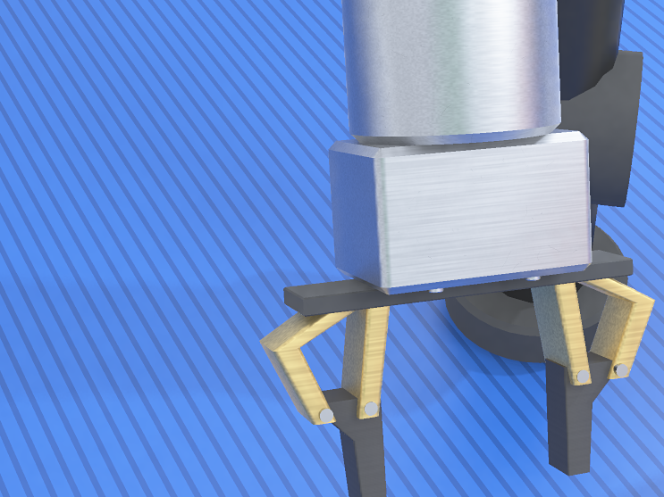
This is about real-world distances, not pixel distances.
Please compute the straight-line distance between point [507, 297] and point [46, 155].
41.2 cm.
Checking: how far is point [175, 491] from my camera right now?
82.8 cm.
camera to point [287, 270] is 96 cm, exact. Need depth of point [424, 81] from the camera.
39.1 cm.
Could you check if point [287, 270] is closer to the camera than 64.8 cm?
No.
